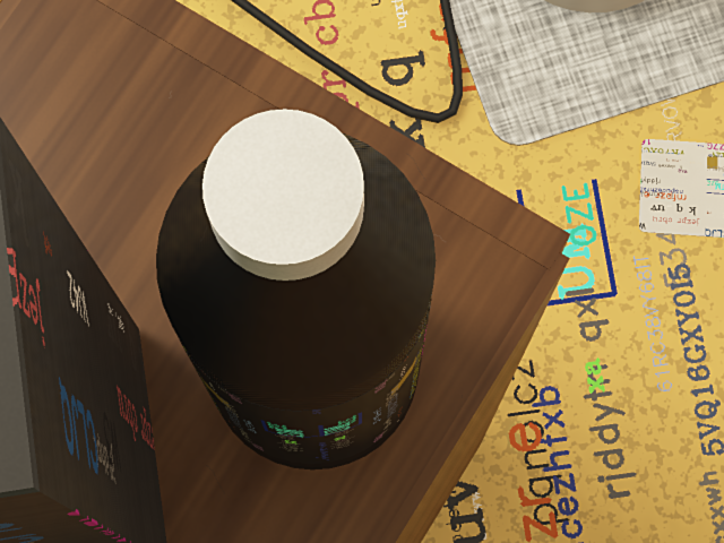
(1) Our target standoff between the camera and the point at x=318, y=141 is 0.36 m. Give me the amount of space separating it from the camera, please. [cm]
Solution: Approximately 31.8 cm.
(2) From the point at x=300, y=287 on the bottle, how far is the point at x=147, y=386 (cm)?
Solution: Approximately 17.1 cm.
